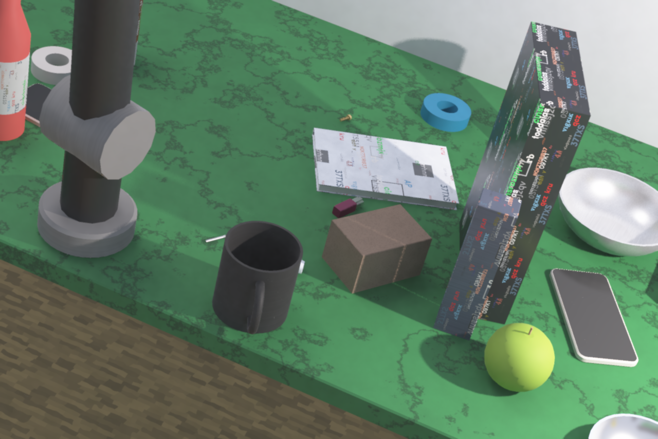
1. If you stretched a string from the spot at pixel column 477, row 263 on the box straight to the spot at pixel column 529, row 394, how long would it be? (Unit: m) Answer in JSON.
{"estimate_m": 0.16}
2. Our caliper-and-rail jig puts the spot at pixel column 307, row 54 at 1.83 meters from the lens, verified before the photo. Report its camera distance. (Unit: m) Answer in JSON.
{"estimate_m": 1.83}
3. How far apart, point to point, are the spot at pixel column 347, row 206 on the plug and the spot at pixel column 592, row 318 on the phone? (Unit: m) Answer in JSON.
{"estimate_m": 0.33}
